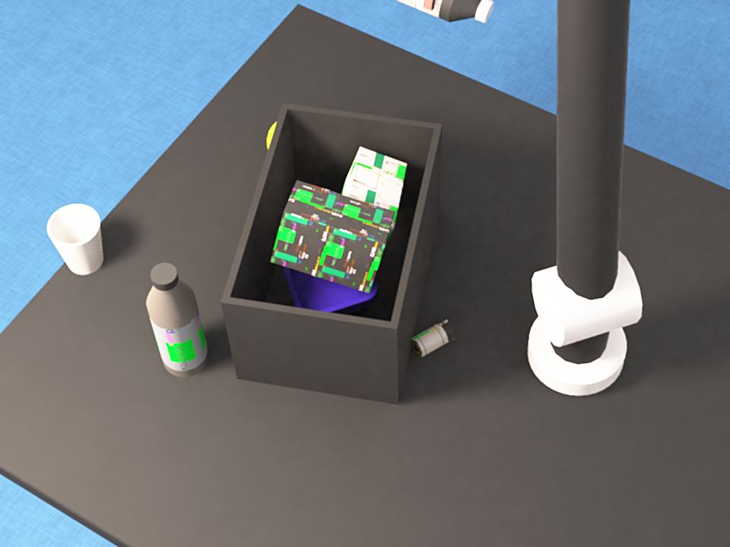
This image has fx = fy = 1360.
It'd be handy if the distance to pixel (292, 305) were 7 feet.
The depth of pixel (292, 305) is 5.6 feet.
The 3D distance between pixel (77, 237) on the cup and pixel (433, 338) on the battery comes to 1.6 feet.
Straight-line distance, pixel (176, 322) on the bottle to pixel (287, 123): 1 foot.
